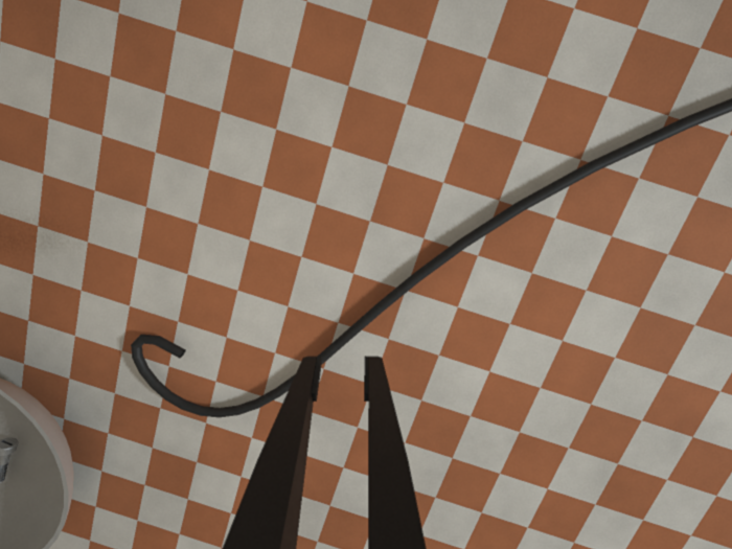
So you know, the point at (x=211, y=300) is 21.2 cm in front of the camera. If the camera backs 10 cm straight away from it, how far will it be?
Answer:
It works out to 31.2 cm.
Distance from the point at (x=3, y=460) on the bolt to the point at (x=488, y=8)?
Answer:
I get 38.5 cm.
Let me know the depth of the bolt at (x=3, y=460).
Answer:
23.4 cm from the camera.
